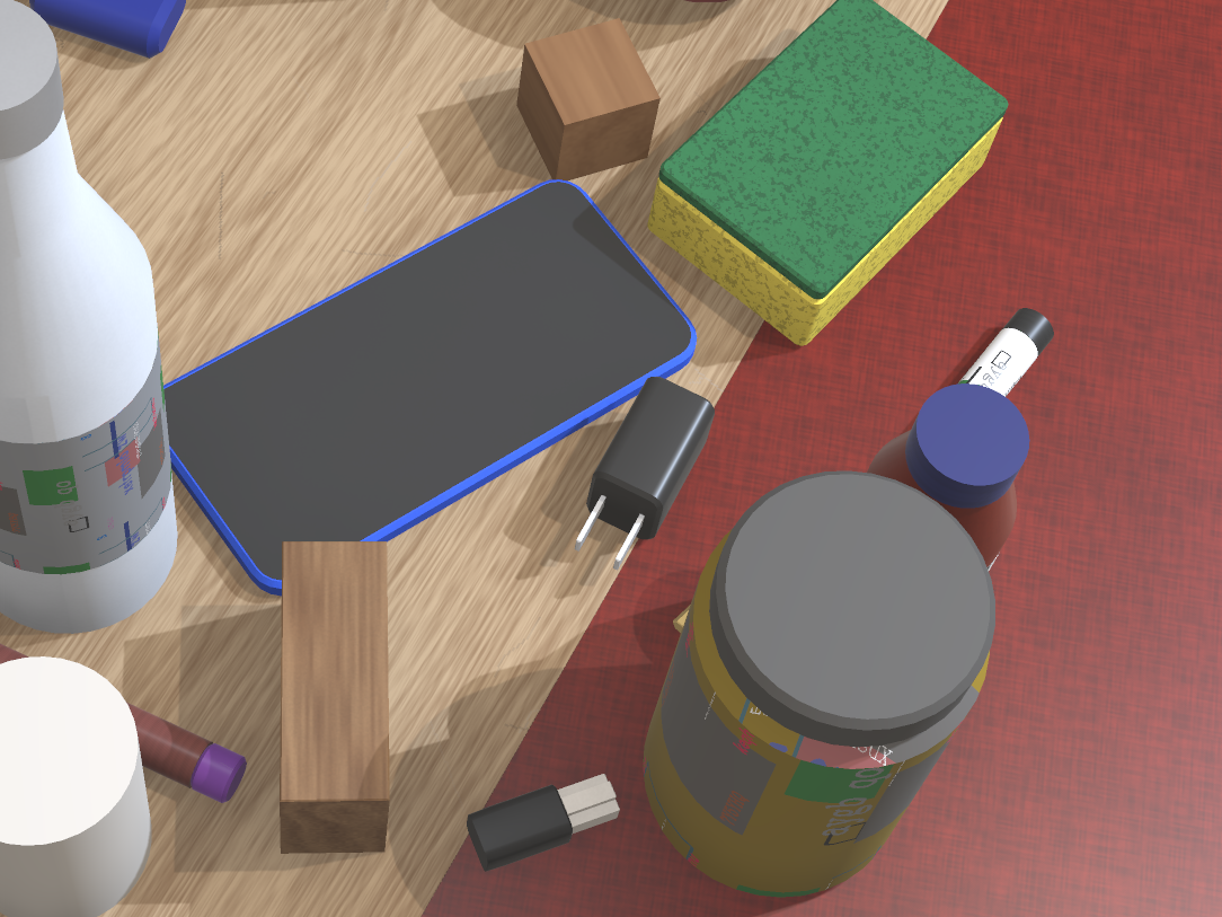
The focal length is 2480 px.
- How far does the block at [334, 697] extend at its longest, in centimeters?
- 8.5 cm
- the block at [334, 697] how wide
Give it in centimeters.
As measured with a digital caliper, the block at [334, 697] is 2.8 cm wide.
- 2.8 cm
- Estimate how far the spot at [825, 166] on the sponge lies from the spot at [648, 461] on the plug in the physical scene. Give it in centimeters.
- 11.6 cm
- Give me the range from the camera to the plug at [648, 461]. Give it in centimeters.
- 71.5 cm
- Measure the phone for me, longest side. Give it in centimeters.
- 15.8 cm
